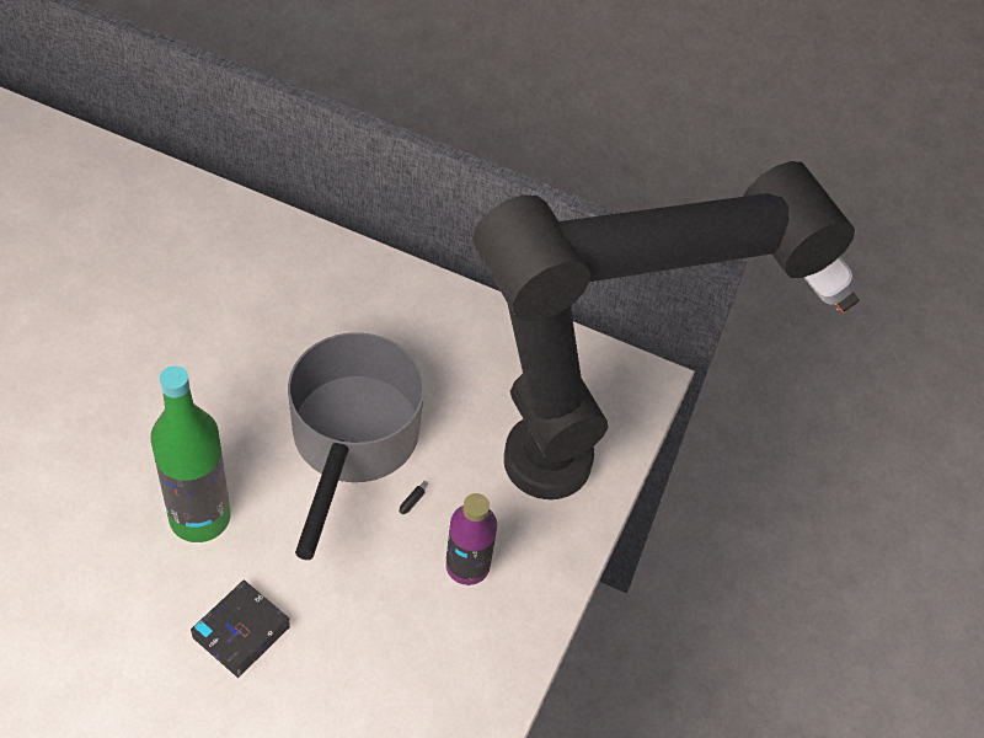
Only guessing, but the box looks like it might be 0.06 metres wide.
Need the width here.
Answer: ~0.09 metres
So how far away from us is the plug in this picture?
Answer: ~1.74 metres
